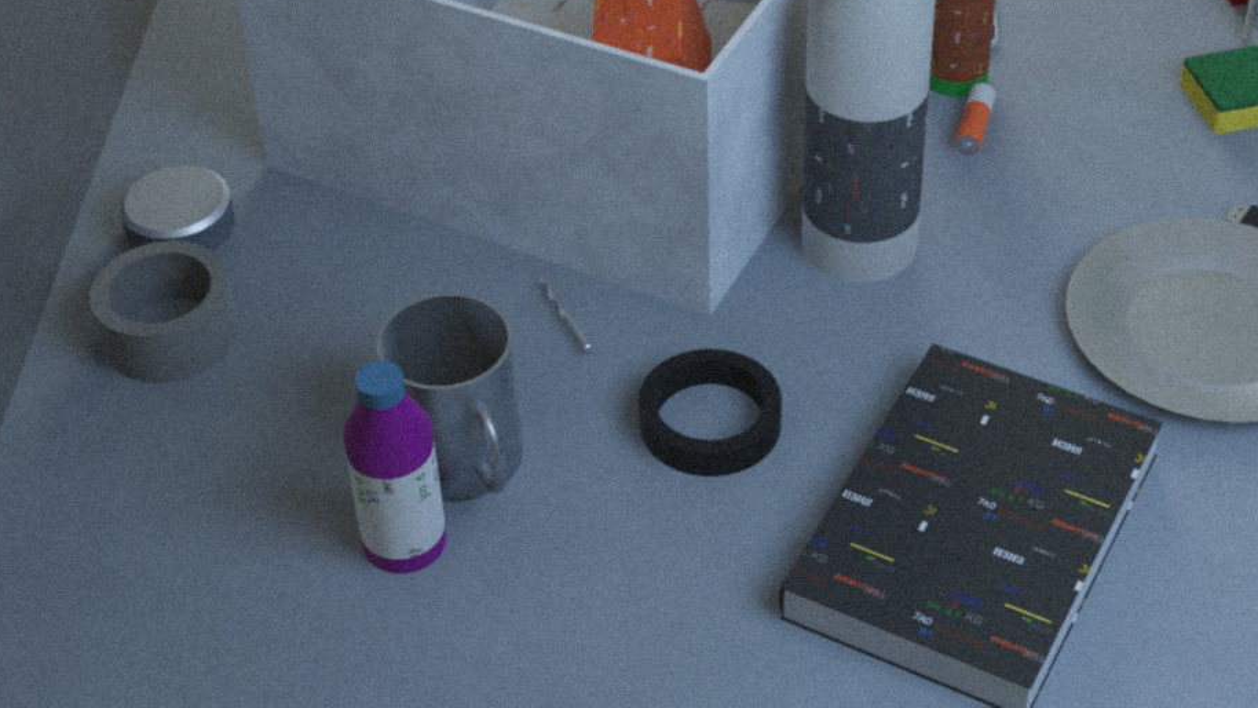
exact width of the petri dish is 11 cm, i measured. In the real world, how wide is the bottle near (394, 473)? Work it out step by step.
Distance: about 136.8 cm
Edge pixels: (350, 474), (435, 460)
Span in pixels = sqrt((435 - 350)^2 + (474 - 460)^2) = 86 px
Focal length: about 2150 px
Actual span = distance * span in pixels / focal length = 136.8 * 86 / 2150 = 5.5 cm
